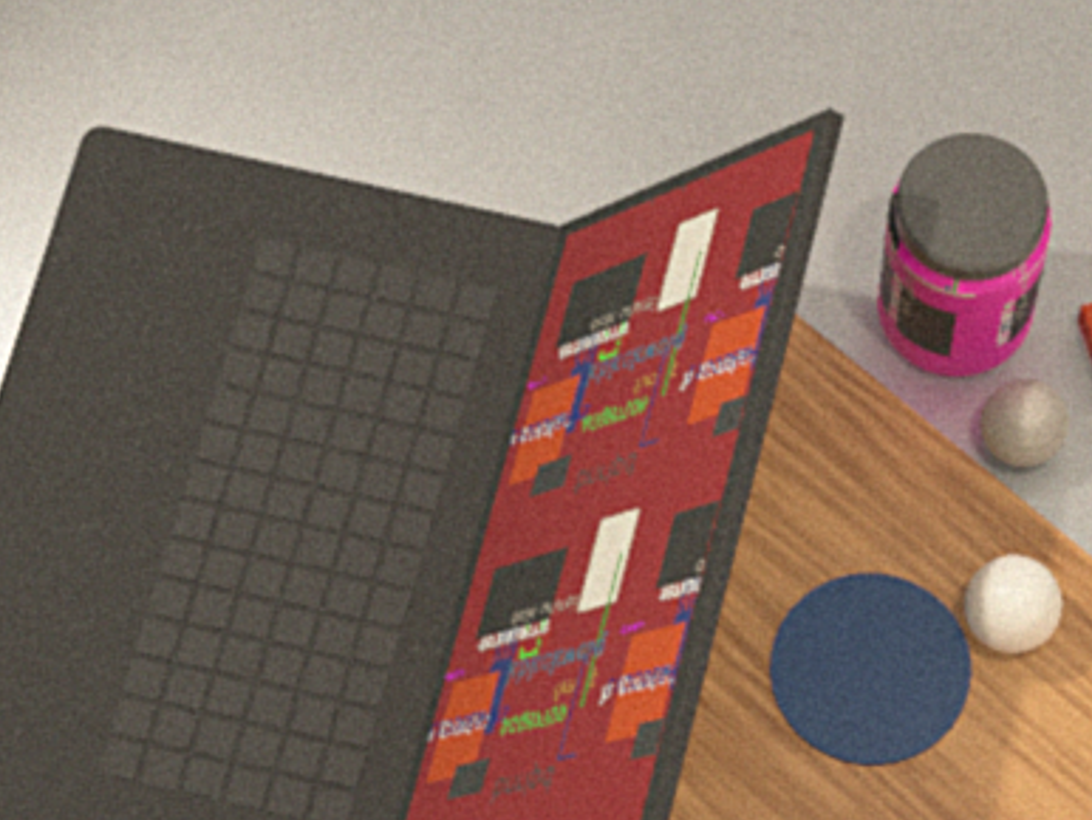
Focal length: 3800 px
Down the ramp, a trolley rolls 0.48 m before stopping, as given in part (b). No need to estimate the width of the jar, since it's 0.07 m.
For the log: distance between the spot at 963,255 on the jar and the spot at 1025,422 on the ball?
0.1 m
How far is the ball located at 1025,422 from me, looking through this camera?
1.71 m
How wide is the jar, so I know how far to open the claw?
0.07 m
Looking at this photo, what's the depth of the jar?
1.66 m
